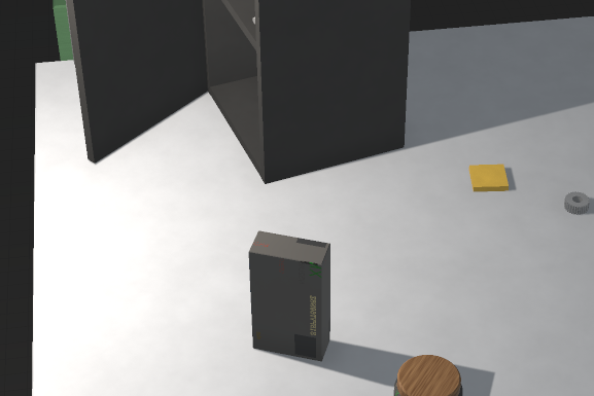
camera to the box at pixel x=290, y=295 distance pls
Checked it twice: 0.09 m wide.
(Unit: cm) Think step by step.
Physical size ≈ 9.0 cm (your figure)
Edges: (250, 296), (329, 296)
Size in the image = 329 - 250 = 79 px
Focal length ≈ 1370 px
Depth = focal length * physical size / size in the image = 1370 * 9.0 / 79 = 156.1 cm
